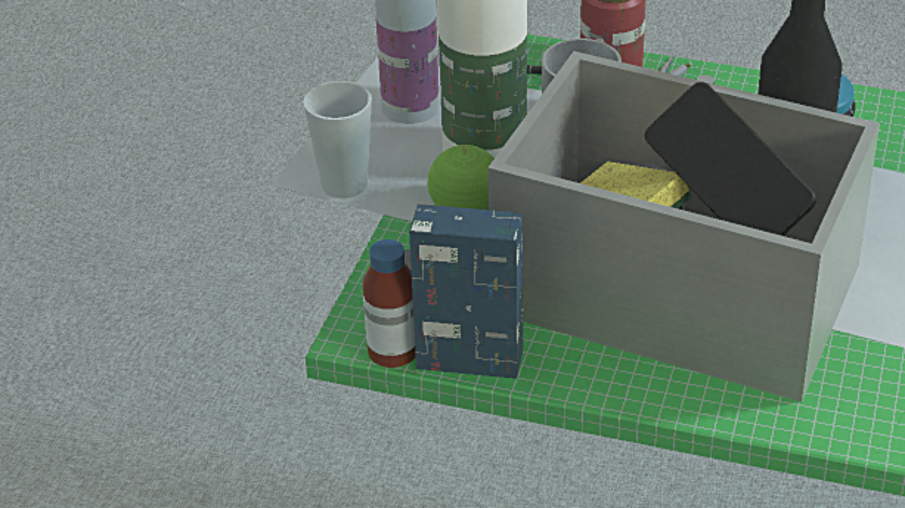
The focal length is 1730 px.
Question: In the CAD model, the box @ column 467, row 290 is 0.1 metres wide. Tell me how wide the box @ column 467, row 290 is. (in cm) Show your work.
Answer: Physical size = 10.0 cm, as given
No estimate is needed, so the answer is 10.0 cm.
